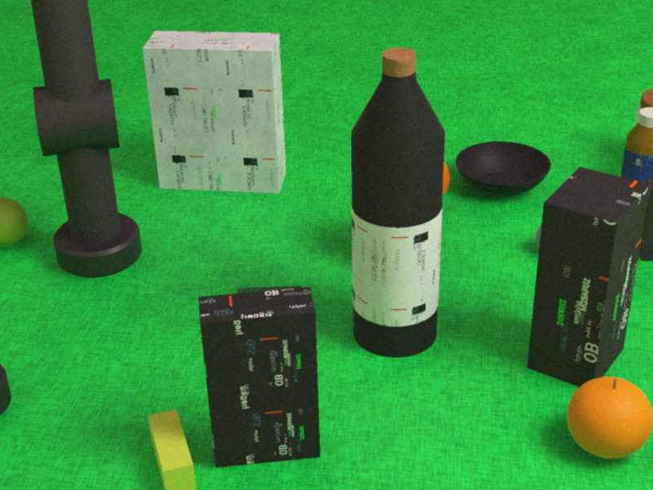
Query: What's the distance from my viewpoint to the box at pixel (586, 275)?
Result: Approximately 994mm.
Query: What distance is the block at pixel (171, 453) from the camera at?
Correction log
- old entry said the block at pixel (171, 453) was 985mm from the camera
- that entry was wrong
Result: Approximately 943mm.
